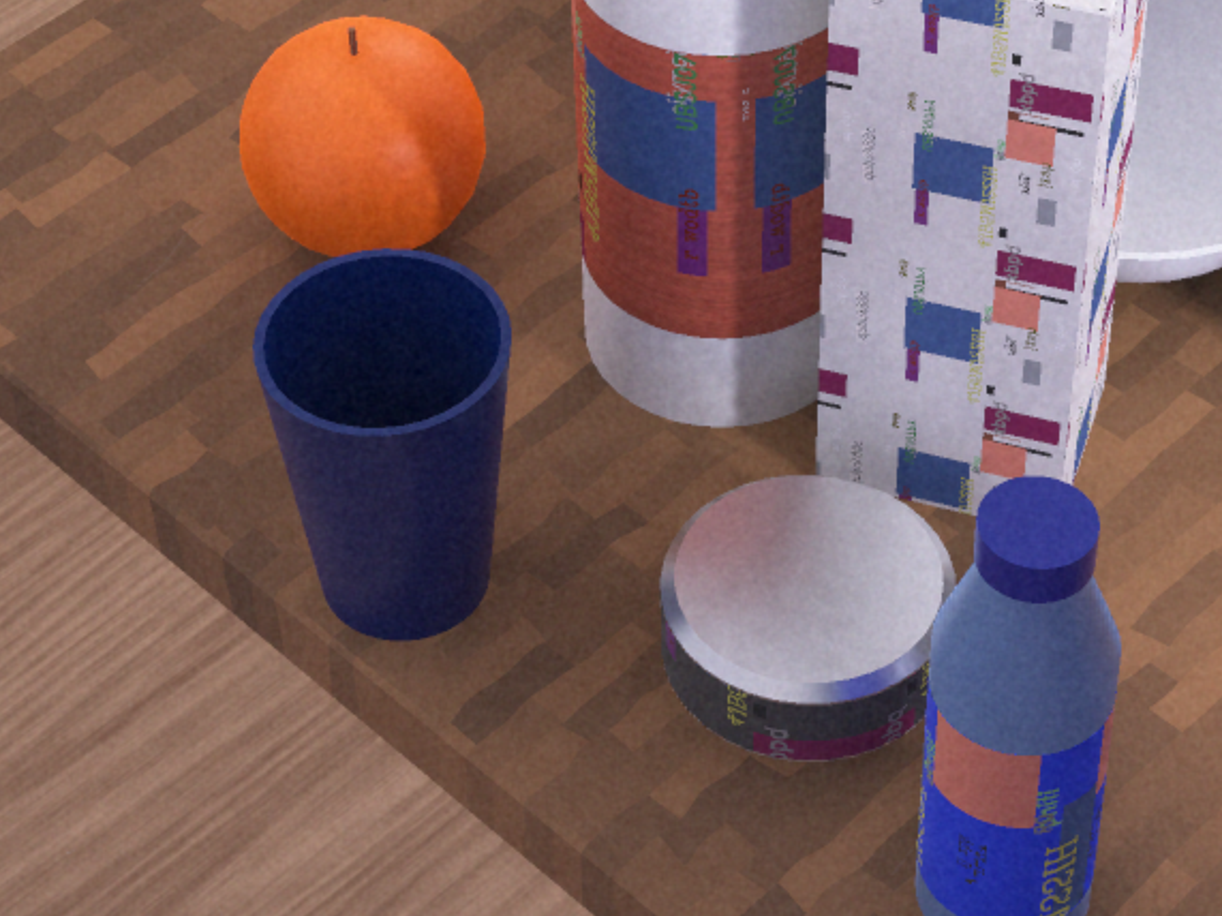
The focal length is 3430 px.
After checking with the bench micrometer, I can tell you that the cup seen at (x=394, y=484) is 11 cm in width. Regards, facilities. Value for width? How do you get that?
Physical size ≈ 11.0 cm, as given
So the width is 11.0 cm.
